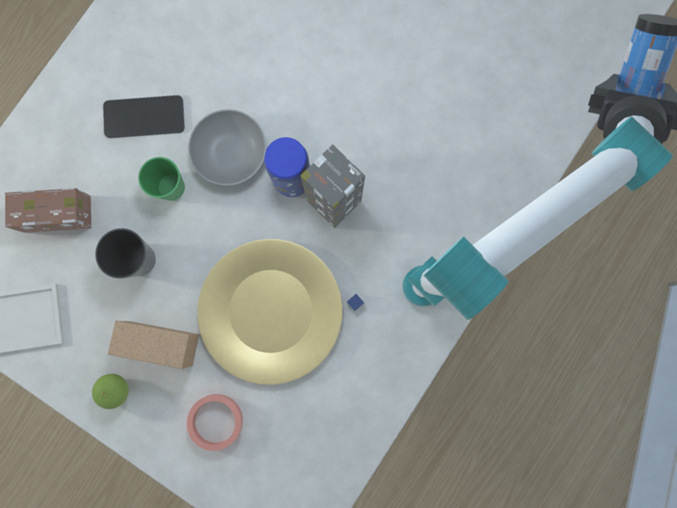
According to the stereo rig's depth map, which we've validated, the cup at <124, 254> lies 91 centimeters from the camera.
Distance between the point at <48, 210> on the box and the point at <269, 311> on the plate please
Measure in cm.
32.8
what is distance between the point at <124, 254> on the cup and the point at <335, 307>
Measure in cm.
30.7
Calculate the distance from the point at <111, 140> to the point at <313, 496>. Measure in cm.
57.8
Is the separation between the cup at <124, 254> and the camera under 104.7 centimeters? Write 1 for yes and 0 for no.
1
